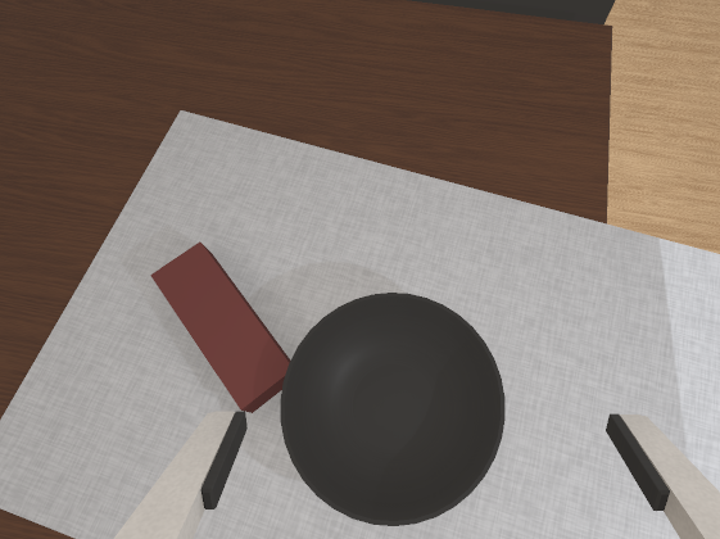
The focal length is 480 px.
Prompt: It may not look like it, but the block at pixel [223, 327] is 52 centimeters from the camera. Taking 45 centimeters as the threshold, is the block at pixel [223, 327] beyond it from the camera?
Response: Yes.

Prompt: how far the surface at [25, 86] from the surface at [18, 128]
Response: 7 centimeters.

